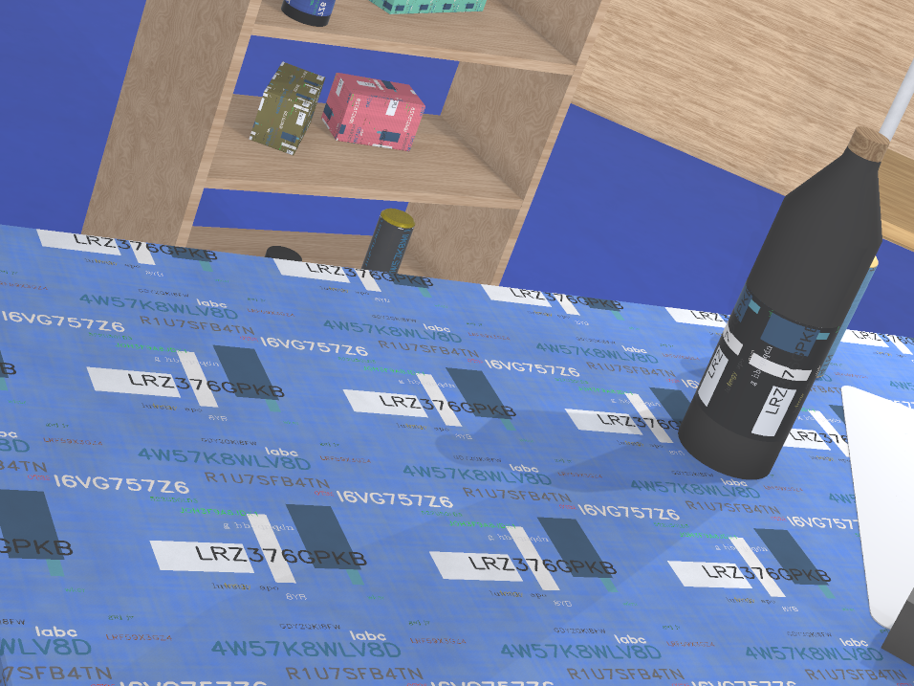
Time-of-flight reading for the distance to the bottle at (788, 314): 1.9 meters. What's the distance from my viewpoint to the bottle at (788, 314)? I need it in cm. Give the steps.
Distance from the camera = 190.0 cm (as stated)
Answer: 190.0 cm
